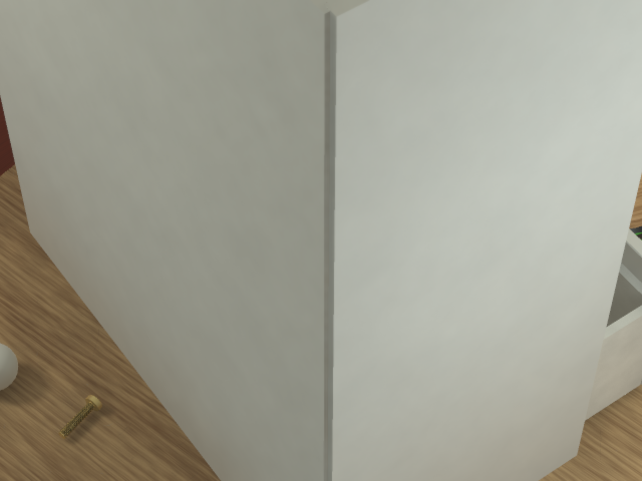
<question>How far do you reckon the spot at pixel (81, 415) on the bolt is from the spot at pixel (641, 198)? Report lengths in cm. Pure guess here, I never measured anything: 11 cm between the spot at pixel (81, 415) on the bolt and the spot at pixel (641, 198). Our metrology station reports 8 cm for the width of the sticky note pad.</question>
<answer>53 cm</answer>
